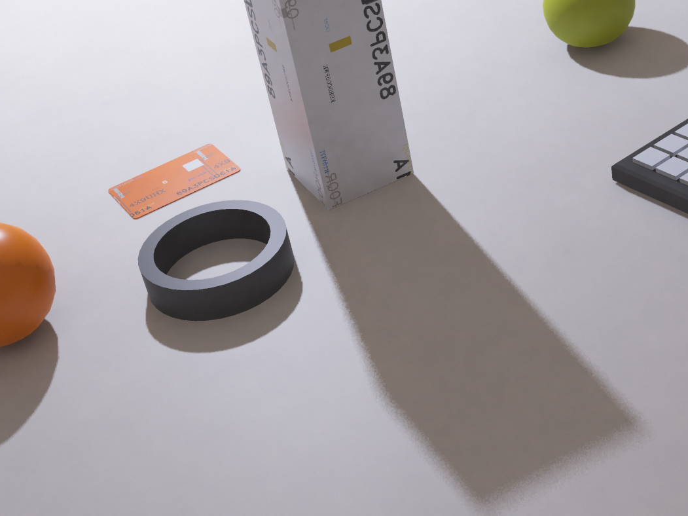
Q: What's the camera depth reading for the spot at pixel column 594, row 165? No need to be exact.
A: 0.86 m
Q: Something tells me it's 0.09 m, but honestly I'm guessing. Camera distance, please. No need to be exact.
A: 0.86 m
